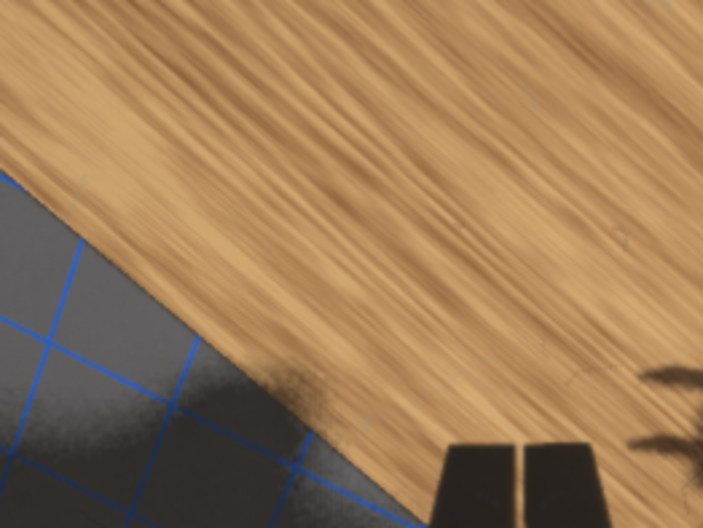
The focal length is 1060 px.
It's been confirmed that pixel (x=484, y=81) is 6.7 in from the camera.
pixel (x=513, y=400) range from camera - 7.2 in.
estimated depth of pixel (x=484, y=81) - 6.7 in.
